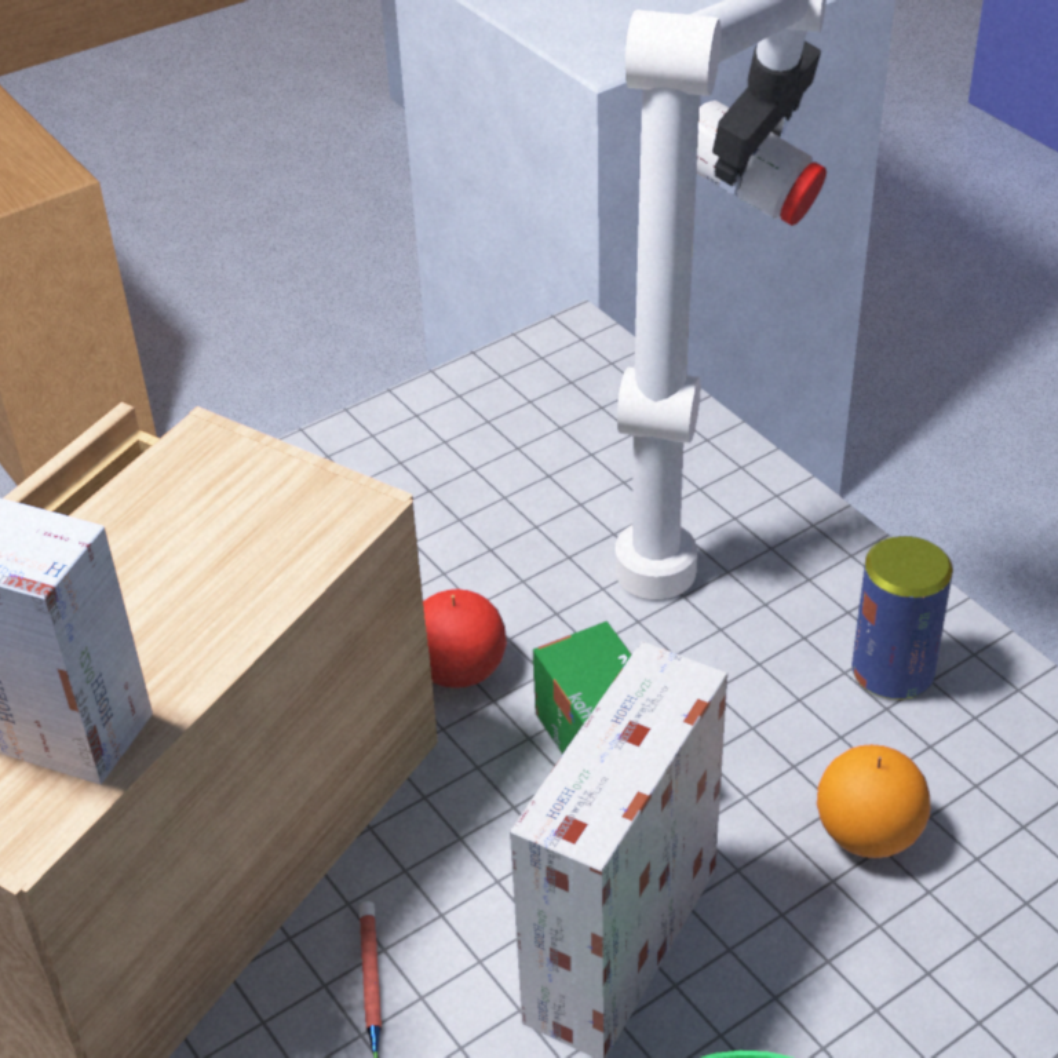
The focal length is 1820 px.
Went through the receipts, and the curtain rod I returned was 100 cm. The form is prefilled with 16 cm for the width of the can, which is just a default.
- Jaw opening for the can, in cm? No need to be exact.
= 6
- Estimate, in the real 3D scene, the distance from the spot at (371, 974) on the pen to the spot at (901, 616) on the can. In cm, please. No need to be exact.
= 47
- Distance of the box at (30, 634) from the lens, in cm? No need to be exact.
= 98
